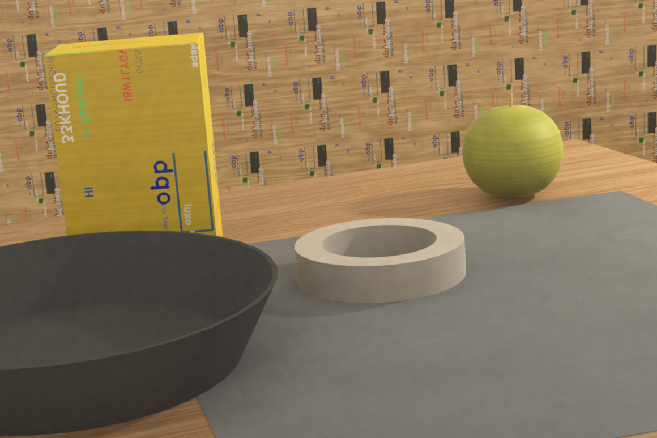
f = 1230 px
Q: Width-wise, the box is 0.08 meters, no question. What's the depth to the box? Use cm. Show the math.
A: Physical size = 8.0 cm (from the question)
Edges: (55, 148), (212, 133)
Apparent size = sqrt((212 - 55)**2 + (148 - 133)**2) = 158 px
Distance from the camera = focal length * physical size / apparent size = 1230 * 8.0 / 158 = 62.3 cm
